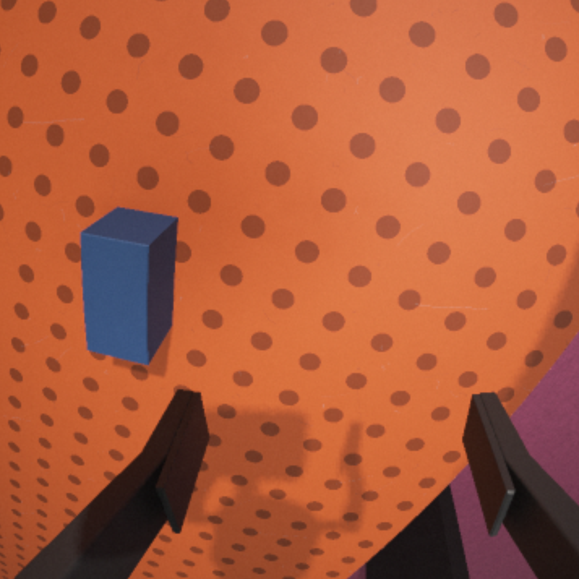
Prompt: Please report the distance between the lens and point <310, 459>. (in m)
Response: Maybe 0.322 m.

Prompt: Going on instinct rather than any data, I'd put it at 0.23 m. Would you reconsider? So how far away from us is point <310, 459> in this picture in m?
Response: Close to 0.322 m.

